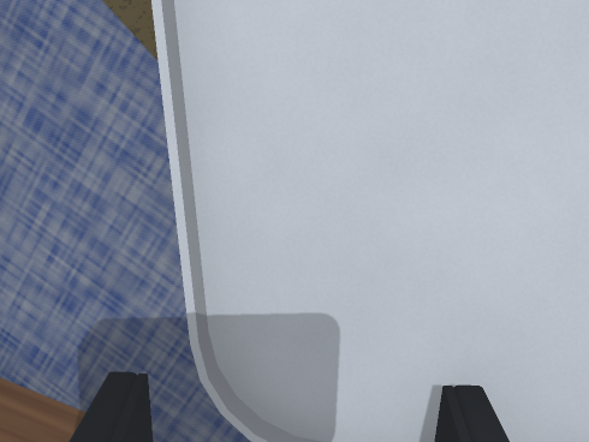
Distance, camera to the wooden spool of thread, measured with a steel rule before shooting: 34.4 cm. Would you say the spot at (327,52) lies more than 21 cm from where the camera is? nope
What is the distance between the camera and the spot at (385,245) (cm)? roughly 15.8 cm
